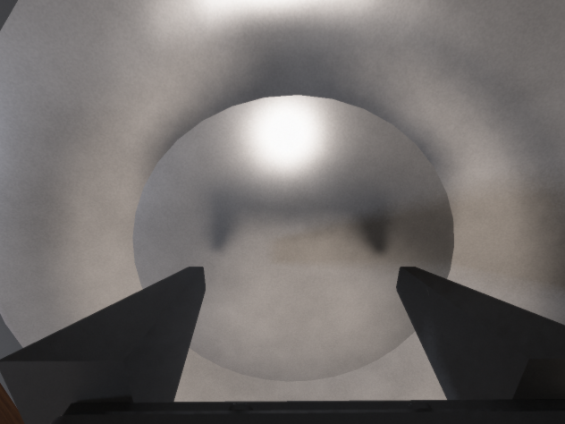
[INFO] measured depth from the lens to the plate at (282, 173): 11 centimeters
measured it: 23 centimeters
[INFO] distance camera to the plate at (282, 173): 23 centimeters
